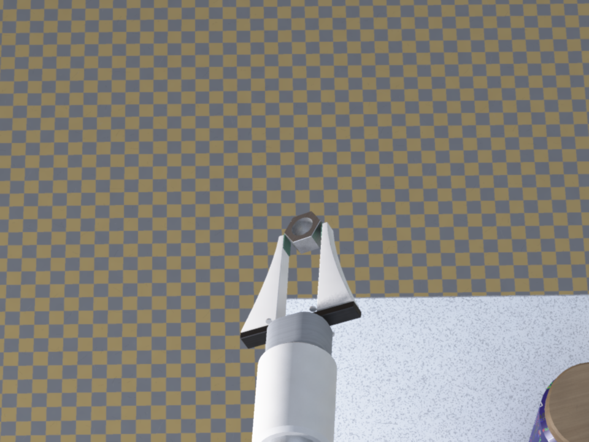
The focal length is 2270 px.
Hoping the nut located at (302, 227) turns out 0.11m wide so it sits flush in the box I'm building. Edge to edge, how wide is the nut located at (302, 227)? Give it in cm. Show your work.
Distance from the camera ≈ 164.4 cm
Endpoints: (288, 238), (321, 227)
Size in the image = √((321 - 288)² + (238 - 227)²) = 35 px
True size = distance from the camera · size in the image / focal length = 164.4 · 35 / 2270 = 2.5 cm
